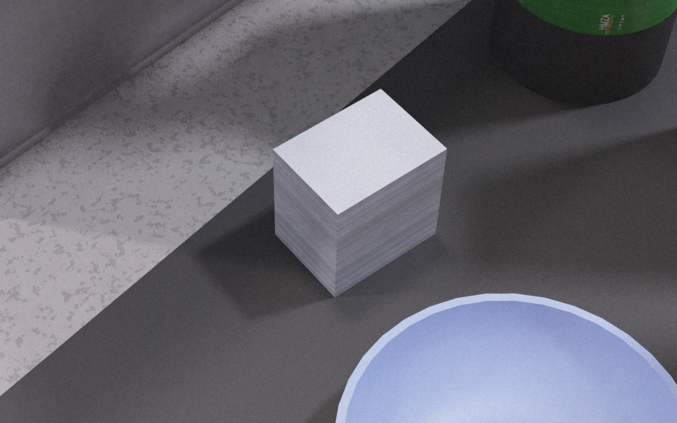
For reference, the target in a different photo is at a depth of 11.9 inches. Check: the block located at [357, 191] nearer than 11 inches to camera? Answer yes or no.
No.
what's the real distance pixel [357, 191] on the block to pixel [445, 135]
3.7 inches.
